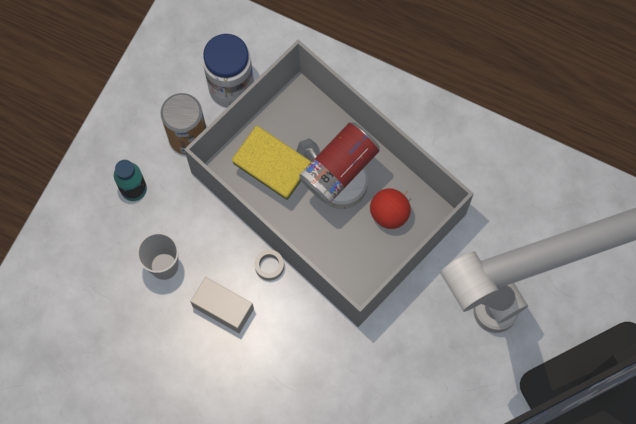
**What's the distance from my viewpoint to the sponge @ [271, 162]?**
roughly 2.13 m

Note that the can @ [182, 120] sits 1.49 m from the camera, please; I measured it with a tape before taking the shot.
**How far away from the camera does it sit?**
1.49 m

